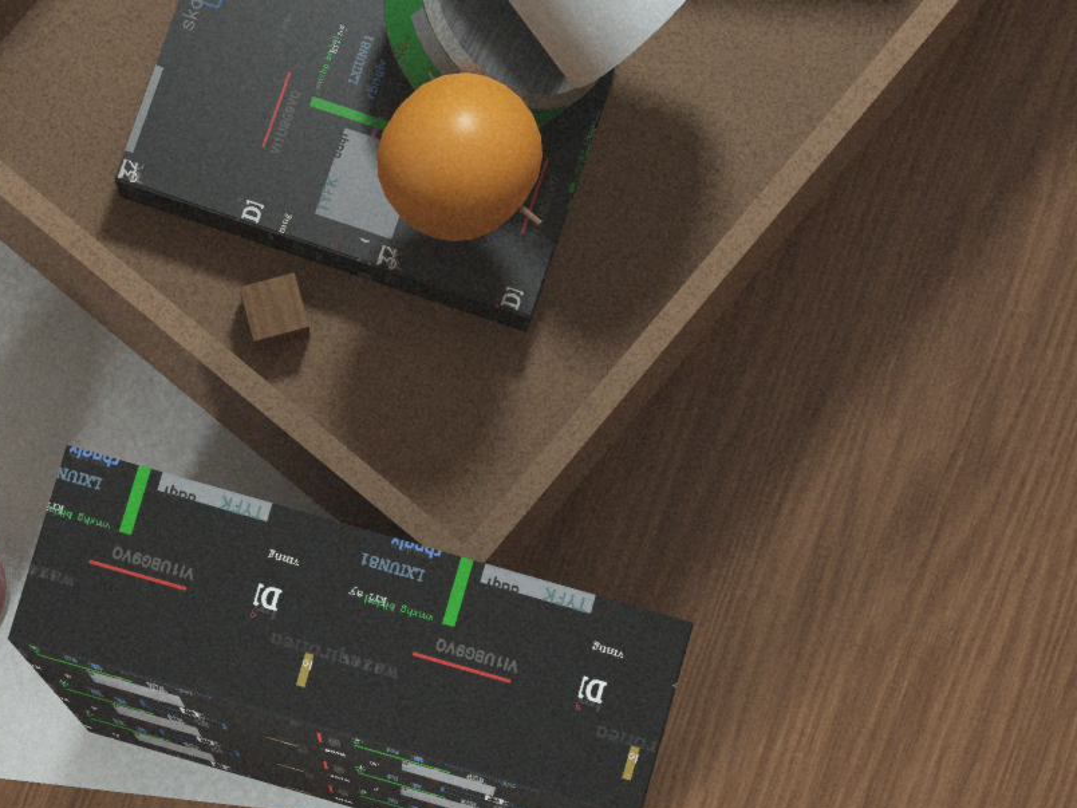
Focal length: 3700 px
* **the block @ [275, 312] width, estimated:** 2 centimetres.
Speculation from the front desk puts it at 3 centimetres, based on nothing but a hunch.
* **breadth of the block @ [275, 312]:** 2 centimetres.
